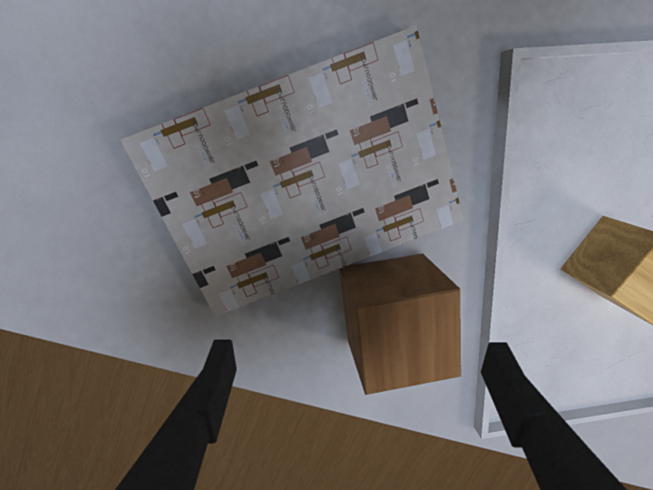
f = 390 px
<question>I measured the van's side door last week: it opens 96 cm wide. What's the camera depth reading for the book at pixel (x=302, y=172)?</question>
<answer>23.2 cm</answer>
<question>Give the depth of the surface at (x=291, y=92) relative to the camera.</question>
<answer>21.7 cm</answer>
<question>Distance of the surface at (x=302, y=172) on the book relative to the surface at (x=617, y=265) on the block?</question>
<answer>21 cm</answer>
